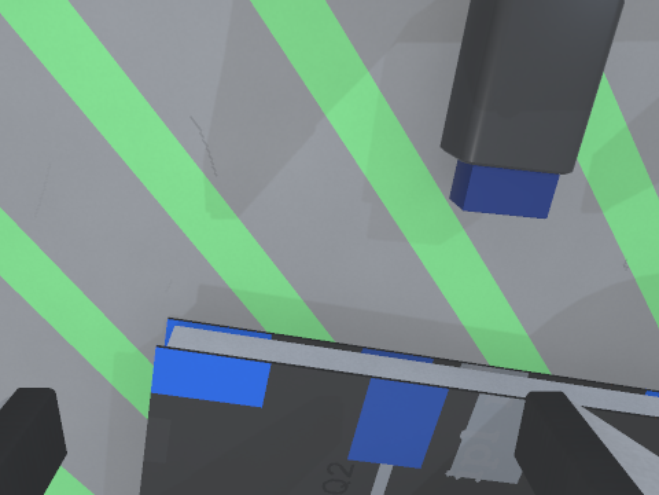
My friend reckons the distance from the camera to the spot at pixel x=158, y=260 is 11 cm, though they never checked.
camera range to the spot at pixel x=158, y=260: 12 cm
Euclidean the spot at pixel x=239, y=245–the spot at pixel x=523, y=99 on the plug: 6.8 cm
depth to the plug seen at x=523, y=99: 9.7 cm
